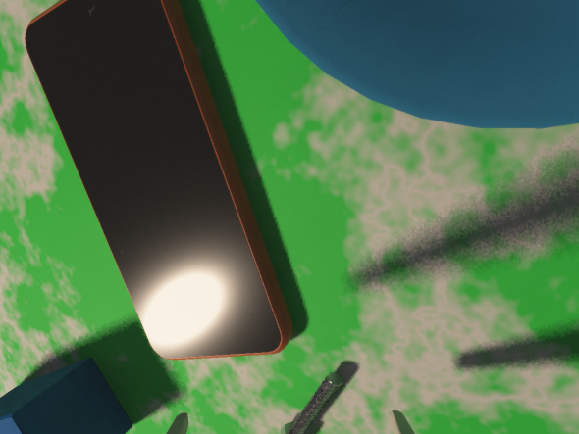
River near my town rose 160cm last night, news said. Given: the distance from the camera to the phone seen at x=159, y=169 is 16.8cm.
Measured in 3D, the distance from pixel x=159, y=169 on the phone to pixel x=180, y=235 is 2.5cm.
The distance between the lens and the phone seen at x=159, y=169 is 16.8cm.
